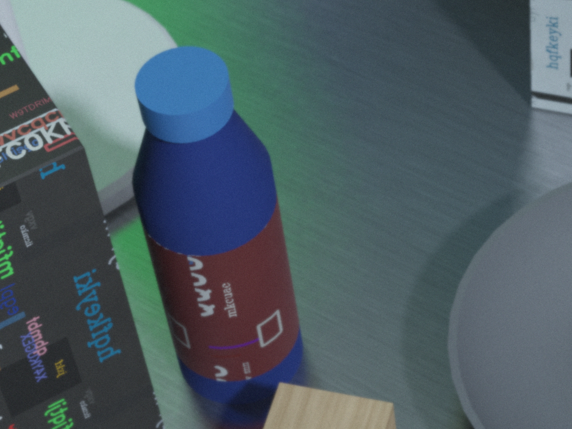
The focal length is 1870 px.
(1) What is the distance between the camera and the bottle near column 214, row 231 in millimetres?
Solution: 612 millimeters.
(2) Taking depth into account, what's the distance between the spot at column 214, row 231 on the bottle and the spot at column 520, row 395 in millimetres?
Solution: 132 millimeters.
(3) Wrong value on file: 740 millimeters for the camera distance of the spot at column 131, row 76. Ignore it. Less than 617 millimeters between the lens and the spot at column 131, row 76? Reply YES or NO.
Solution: NO.
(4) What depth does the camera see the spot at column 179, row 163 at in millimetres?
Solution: 599 millimeters.
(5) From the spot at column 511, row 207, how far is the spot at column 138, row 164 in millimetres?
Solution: 181 millimeters.
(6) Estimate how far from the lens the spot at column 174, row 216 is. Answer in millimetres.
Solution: 610 millimeters.
